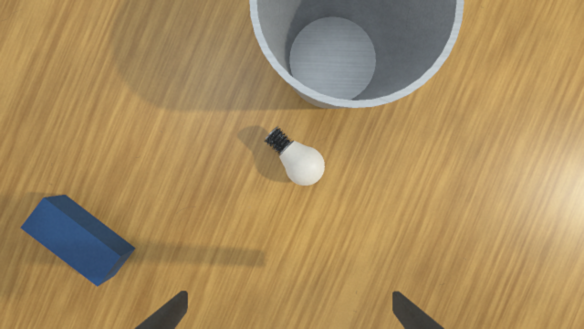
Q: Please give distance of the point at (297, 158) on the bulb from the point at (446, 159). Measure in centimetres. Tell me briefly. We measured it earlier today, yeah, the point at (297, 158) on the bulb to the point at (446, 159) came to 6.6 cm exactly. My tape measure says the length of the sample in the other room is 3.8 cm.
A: I get 6.6 cm.
